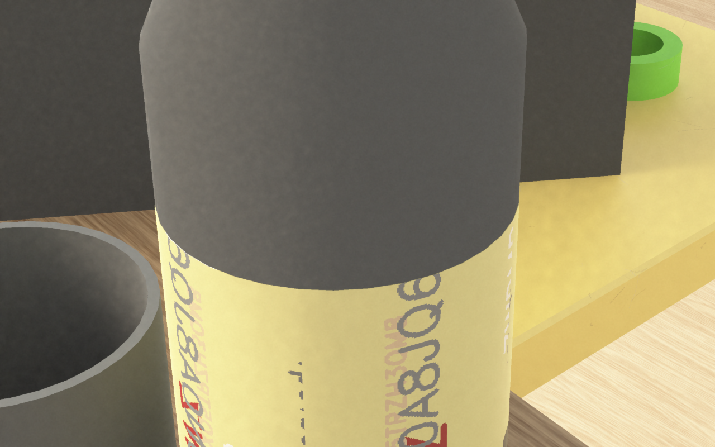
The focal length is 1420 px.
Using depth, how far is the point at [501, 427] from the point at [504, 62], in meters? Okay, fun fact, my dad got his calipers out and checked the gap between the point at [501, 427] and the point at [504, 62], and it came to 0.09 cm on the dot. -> Roughly 0.09 m. The 0.09 cm figure must have the wrong number or unit.
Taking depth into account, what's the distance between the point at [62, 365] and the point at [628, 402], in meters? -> approx. 1.174 m
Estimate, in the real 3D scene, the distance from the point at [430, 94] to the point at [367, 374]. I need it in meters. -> approx. 0.059 m
